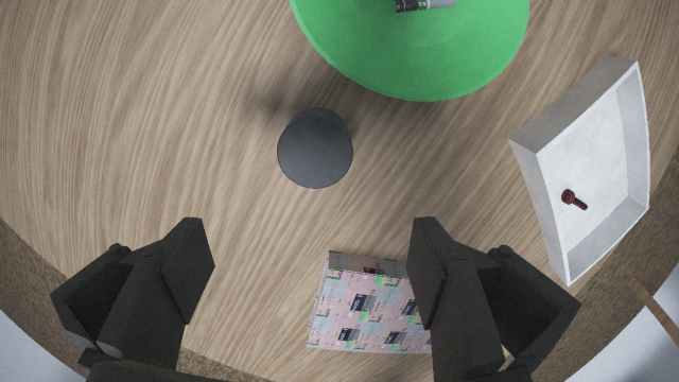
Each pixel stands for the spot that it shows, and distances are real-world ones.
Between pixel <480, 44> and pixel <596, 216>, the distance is 10.8 in.
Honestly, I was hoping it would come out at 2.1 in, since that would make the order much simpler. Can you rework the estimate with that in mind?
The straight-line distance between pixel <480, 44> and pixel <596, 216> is 10.8 in.
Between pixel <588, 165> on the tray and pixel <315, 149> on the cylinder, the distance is 11.2 in.
